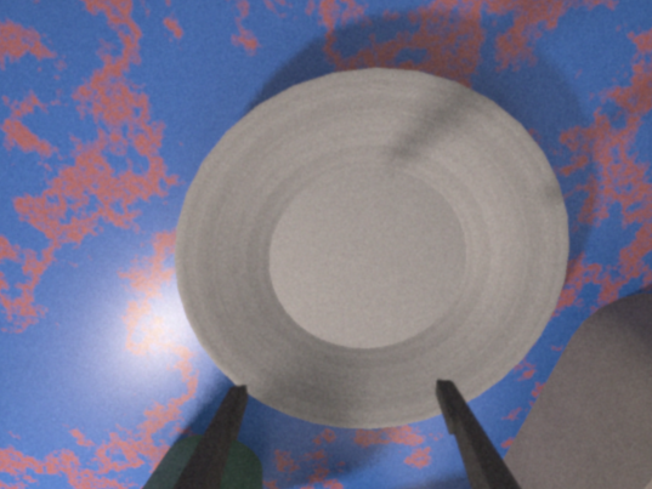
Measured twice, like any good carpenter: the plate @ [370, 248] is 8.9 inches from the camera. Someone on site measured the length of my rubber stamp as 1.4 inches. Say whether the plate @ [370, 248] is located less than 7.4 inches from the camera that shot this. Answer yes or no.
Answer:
No
